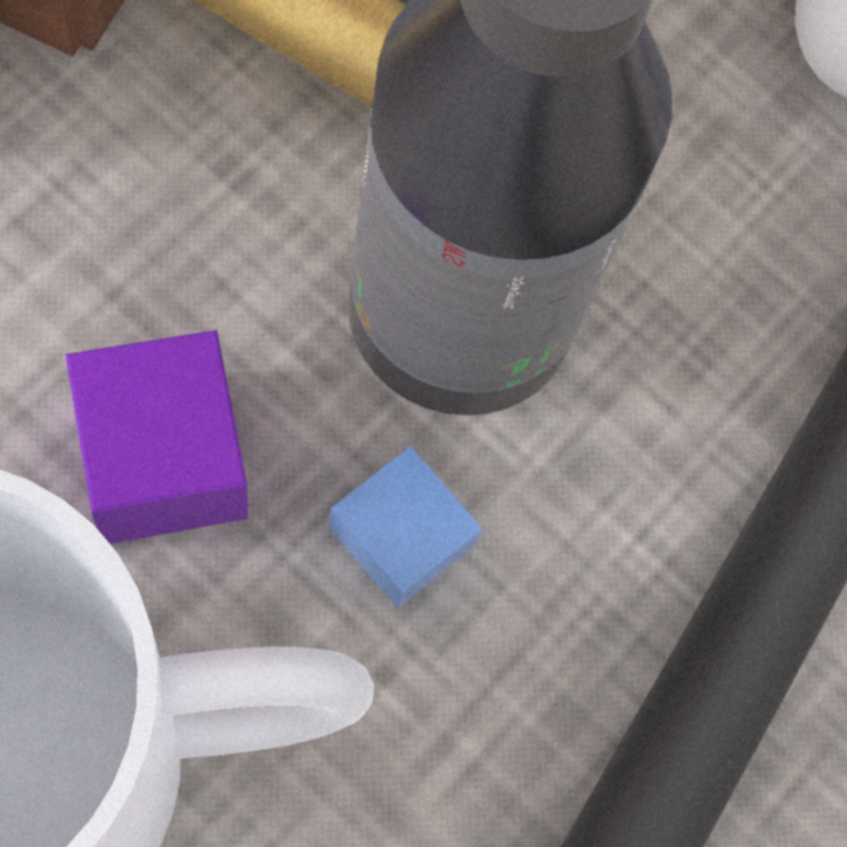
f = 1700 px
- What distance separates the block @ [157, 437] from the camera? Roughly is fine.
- Around 0.34 m.
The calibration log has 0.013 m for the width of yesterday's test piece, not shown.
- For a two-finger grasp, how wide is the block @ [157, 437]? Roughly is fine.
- Around 0.03 m.
